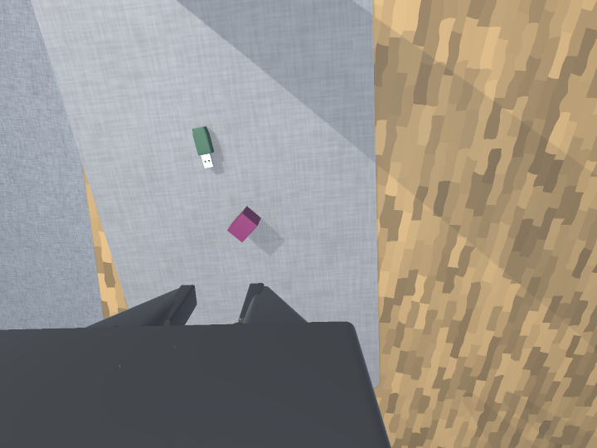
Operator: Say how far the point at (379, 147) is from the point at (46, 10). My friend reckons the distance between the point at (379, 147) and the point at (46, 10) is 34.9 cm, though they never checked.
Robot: 29.6 cm
